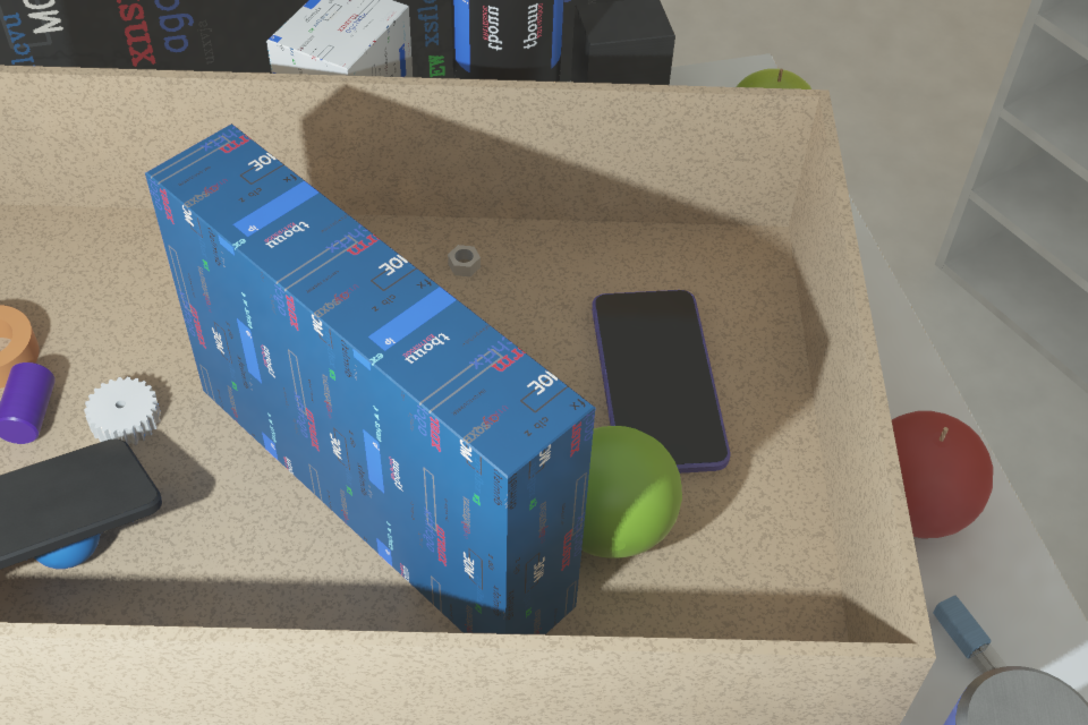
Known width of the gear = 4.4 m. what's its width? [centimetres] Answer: It looks closer to 4.4 cm, so I'd double-check that 4.4 m.
